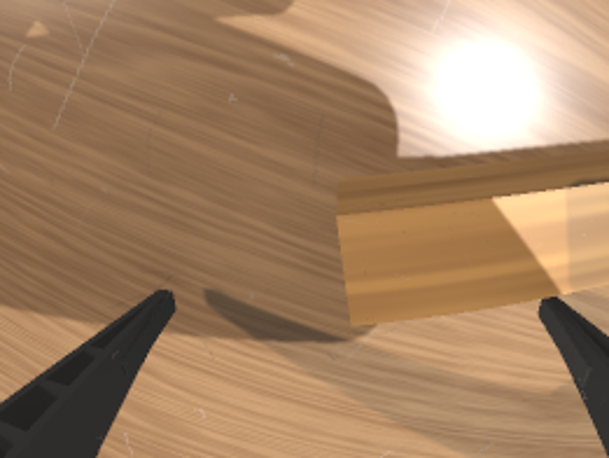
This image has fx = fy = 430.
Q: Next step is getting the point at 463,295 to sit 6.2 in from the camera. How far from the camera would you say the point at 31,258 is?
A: 4.4 in.
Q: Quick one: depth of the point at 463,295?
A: Depth: 3.1 in.
